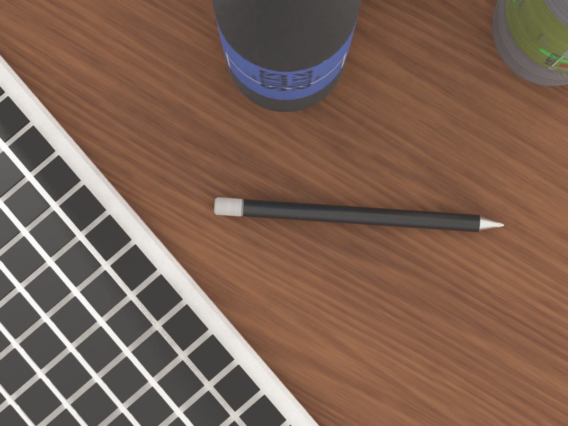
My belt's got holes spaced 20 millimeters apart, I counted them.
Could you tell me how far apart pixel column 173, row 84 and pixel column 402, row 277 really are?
148 millimeters.
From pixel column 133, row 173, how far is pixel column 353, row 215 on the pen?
111 millimeters.
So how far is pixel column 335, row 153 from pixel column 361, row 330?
88 millimeters.
